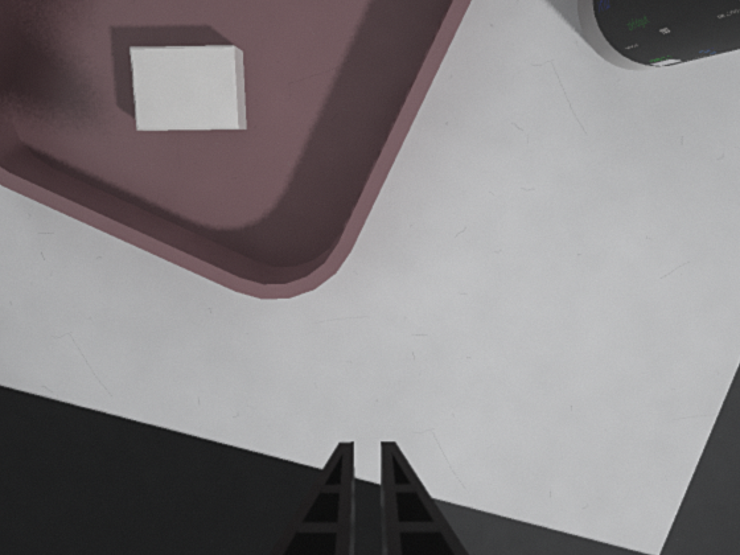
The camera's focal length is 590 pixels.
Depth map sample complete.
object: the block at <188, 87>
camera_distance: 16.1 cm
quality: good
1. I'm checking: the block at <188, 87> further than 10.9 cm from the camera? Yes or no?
Yes.
